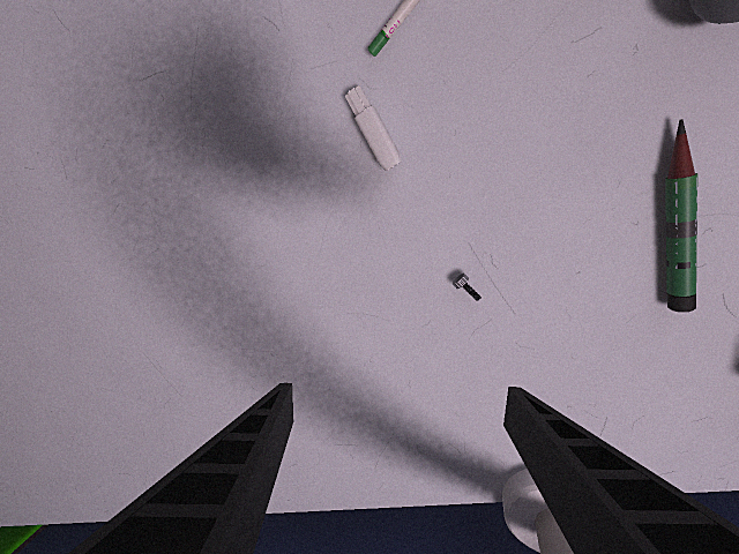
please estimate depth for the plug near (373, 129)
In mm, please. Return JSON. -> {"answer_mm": 223}
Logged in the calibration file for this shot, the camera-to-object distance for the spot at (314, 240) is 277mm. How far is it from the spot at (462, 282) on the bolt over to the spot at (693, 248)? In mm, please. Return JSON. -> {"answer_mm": 134}
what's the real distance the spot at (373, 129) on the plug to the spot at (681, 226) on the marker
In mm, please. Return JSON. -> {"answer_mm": 194}
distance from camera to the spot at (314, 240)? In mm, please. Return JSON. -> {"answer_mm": 277}
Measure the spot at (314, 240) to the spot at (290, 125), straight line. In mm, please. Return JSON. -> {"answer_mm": 88}
